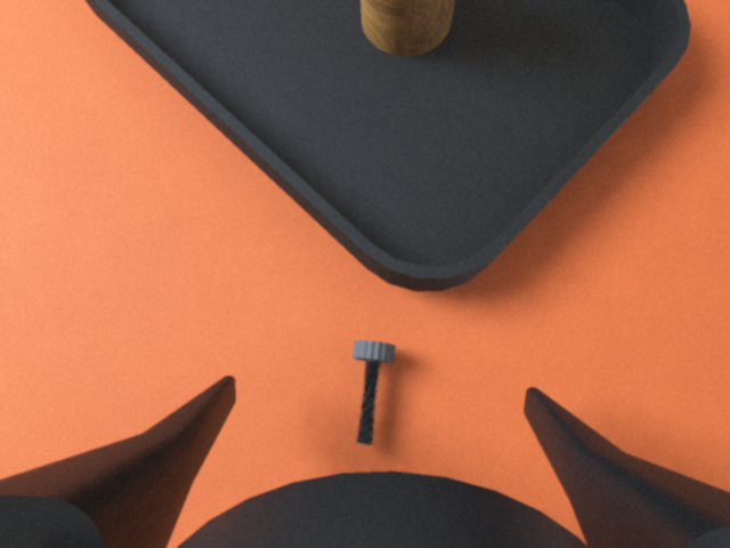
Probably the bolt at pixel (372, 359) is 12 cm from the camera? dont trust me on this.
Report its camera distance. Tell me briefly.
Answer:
Around 15.3 cm.
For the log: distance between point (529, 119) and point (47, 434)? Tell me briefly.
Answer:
My estimate is 21.5 cm.
